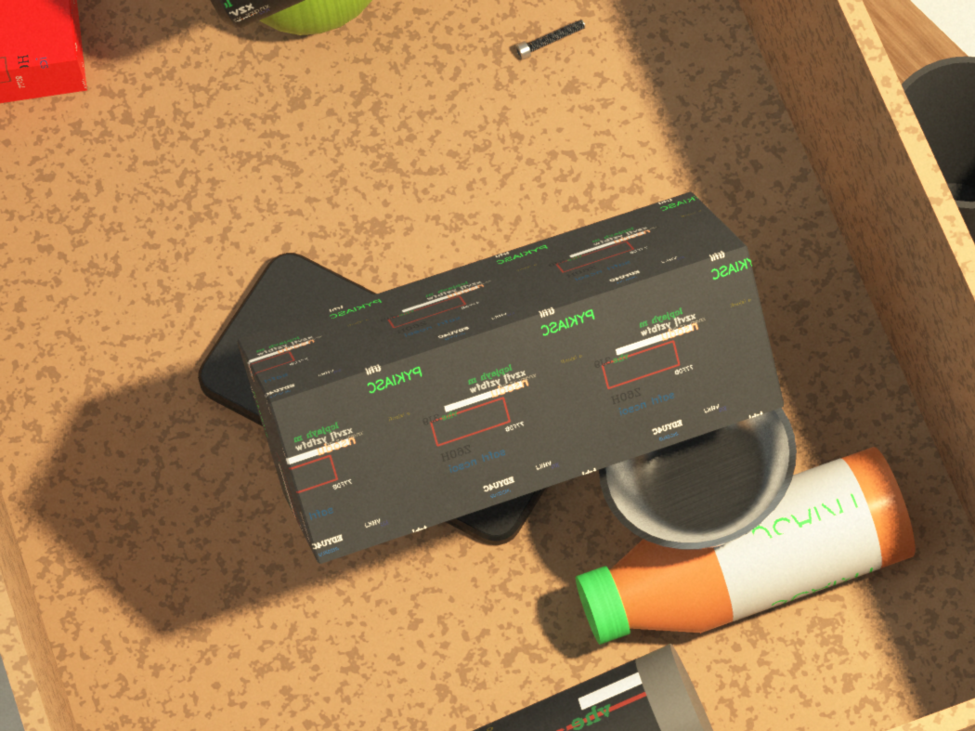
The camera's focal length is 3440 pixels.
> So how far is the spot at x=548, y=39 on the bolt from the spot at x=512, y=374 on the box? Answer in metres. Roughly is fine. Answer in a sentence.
Going straight from the spot at x=548, y=39 on the bolt to the spot at x=512, y=374 on the box covers 0.3 m.
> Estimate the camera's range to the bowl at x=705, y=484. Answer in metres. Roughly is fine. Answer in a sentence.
Measured from the camera, the bowl at x=705, y=484 is 1.4 m away.
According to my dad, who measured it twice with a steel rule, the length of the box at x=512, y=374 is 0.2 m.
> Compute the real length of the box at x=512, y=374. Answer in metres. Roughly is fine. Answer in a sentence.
The span of the box at x=512, y=374 along its longest direction is 0.2 m.
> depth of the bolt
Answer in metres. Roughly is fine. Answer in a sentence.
The range from the camera to the bolt is 1.5 m.
